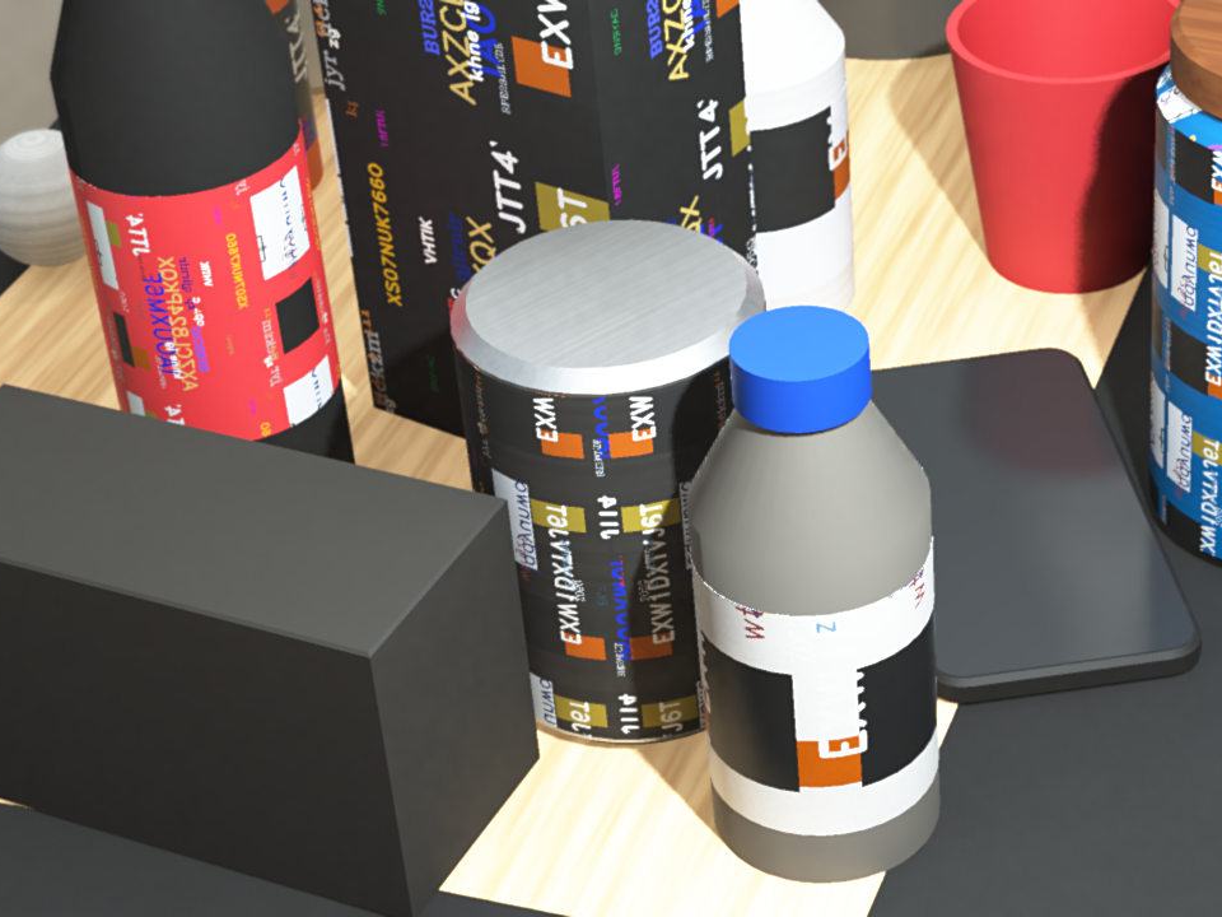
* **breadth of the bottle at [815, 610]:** 0.05 m.
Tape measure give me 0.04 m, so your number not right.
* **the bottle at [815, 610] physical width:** 0.04 m.
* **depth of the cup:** 0.65 m.
